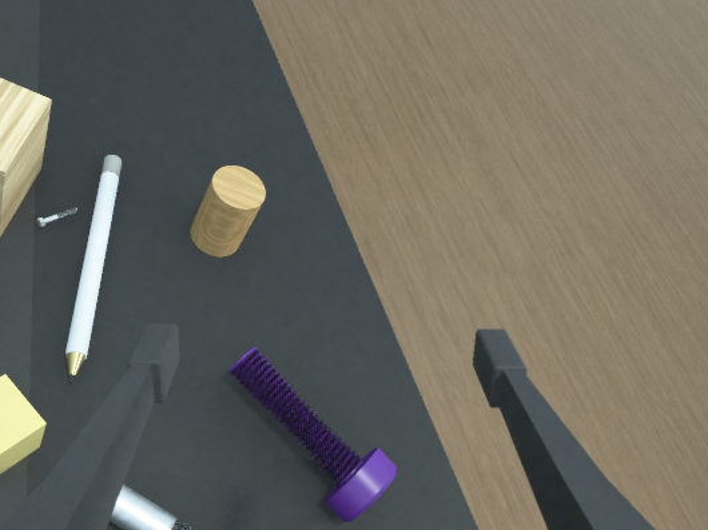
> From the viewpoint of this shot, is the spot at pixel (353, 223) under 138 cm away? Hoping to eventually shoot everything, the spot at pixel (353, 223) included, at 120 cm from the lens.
No
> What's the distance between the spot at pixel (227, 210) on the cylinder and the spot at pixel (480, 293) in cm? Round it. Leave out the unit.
140
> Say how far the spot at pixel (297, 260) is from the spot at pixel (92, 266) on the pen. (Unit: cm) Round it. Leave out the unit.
13
